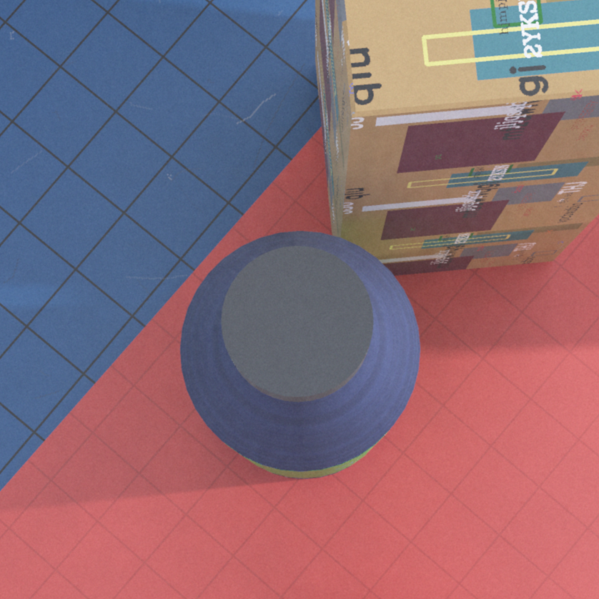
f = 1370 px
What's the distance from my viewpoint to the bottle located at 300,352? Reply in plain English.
10.5 inches, roughly.

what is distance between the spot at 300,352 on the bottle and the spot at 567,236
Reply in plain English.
Around 5.8 inches.

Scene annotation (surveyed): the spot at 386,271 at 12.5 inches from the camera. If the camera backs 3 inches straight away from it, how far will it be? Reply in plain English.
It works out to 15.5 inches.

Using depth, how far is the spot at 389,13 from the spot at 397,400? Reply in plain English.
3.8 inches

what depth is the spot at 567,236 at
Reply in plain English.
Depth: 15.4 inches.

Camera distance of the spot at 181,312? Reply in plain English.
The depth is 17 inches.

